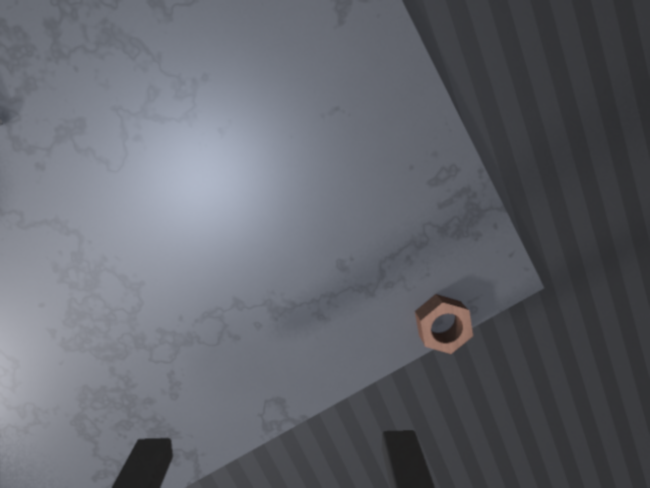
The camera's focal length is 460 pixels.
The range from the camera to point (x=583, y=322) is 165 mm.
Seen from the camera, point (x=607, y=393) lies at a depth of 173 mm.
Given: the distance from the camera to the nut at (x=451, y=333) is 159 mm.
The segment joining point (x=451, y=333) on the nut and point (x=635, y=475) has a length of 106 mm.
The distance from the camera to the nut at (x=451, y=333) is 159 mm.
